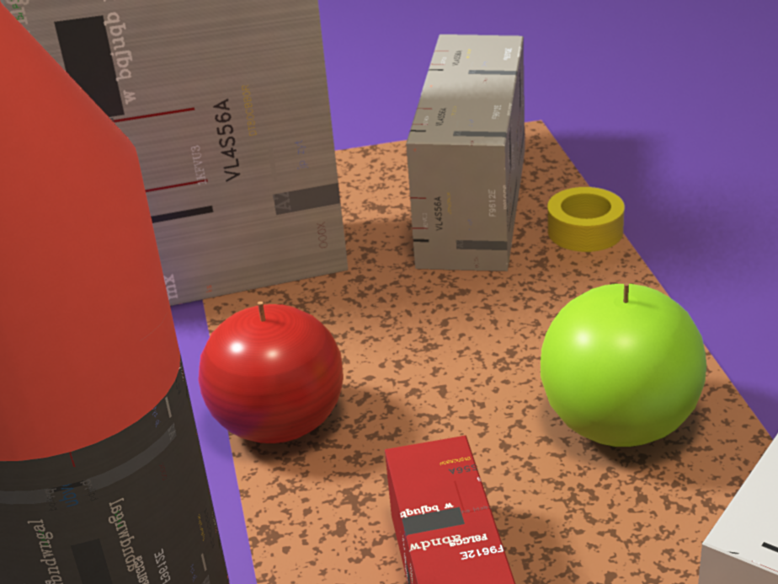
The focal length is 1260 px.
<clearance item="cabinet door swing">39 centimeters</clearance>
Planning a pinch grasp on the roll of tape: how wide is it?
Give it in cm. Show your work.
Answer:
Distance ≈ 78.4 cm
Edges: (547, 219), (623, 219)
Size in pixels = 623 - 547 = 76 px
Physical size = distance · size in pixels / focal length = 78.4 · 76 / 1260 = 4.7 cm
